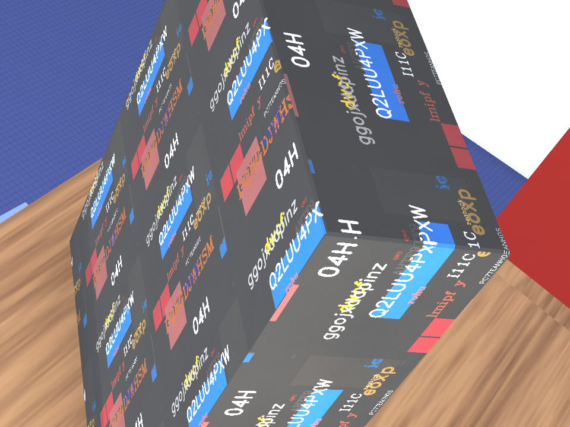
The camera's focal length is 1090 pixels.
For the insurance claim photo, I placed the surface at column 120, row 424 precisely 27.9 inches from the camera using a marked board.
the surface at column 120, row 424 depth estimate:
27.9 inches
